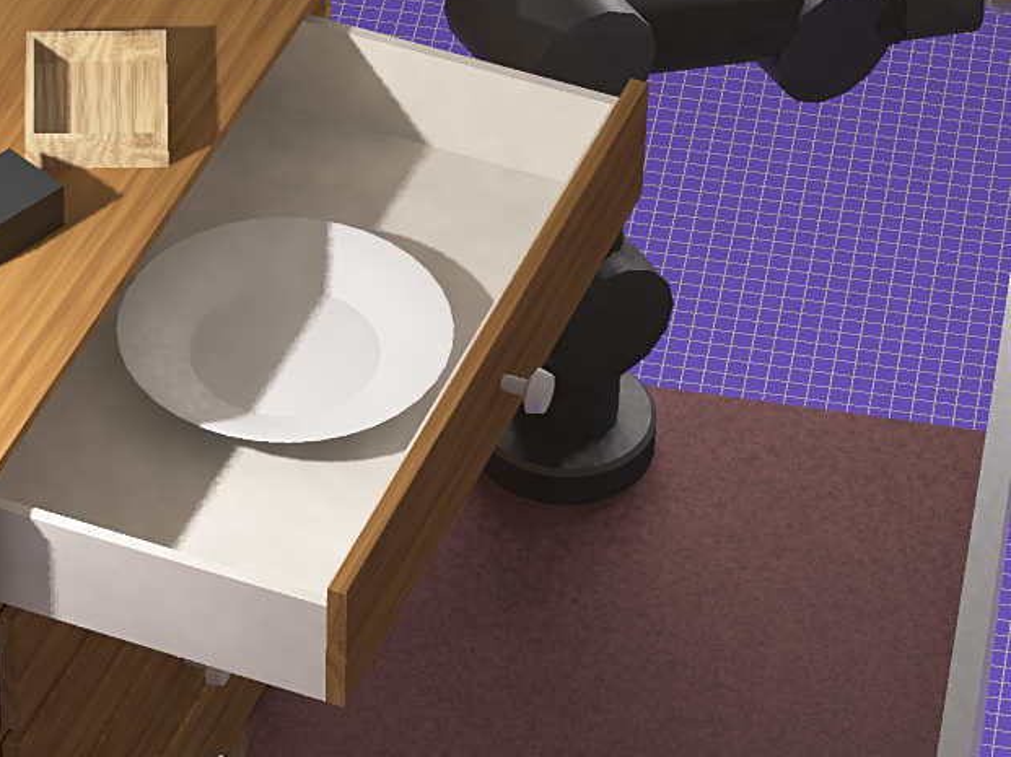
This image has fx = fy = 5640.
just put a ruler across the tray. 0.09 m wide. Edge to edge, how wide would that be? 0.09 m
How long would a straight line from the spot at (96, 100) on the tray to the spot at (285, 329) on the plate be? 0.19 m
